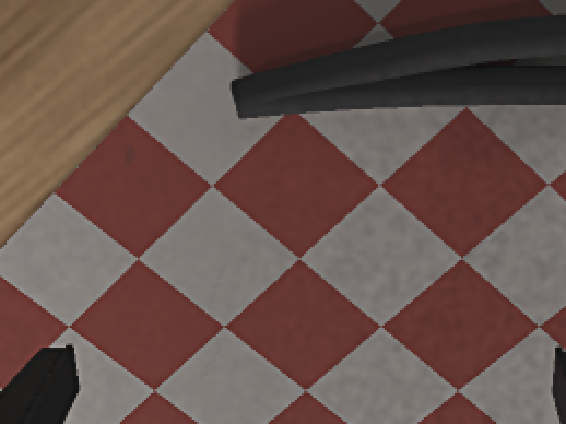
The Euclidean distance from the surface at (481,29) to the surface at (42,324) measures 9 centimeters.
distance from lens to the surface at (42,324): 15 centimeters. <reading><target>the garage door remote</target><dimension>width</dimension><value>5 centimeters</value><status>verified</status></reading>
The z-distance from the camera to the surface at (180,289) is 14 centimeters.
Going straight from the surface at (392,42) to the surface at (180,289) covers 5 centimeters.
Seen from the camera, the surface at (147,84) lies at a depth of 13 centimeters.
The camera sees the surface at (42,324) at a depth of 15 centimeters.
